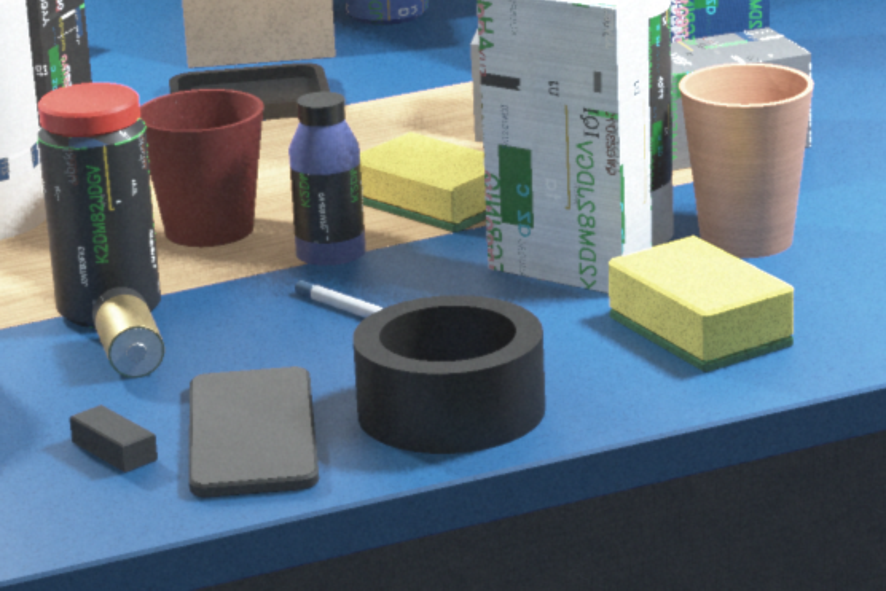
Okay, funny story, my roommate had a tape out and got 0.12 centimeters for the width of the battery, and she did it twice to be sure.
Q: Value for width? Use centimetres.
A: That 0.12 centimeters doesn't fit this picture. I'd estimate 3 centimeters.
